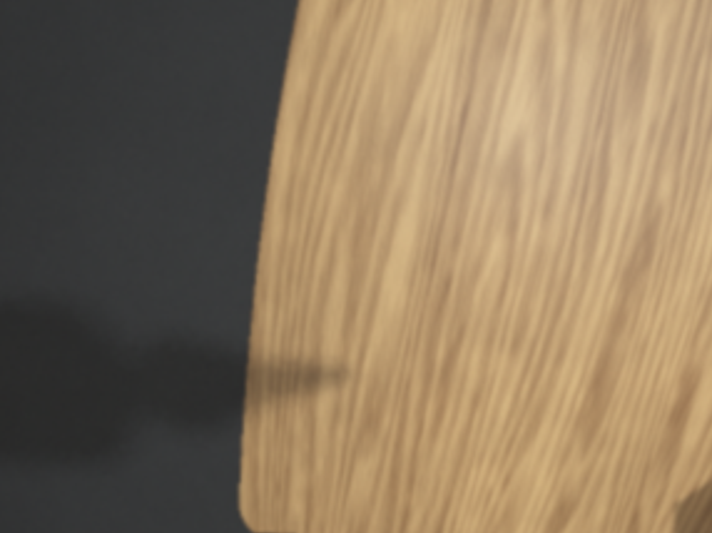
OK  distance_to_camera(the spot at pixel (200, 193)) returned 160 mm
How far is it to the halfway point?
80 mm
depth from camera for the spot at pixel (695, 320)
151 mm
